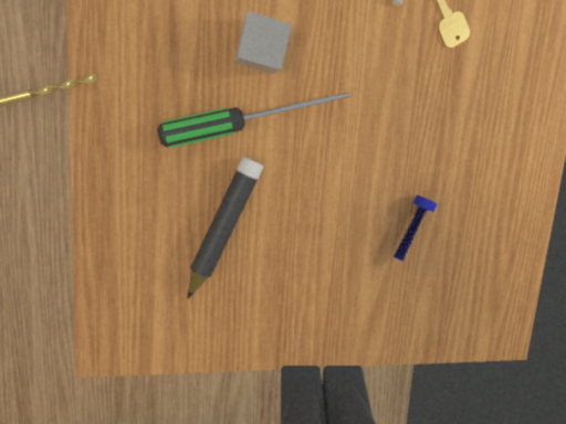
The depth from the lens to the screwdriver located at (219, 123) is 13 in.
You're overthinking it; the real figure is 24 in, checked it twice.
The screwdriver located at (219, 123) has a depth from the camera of 24 in.
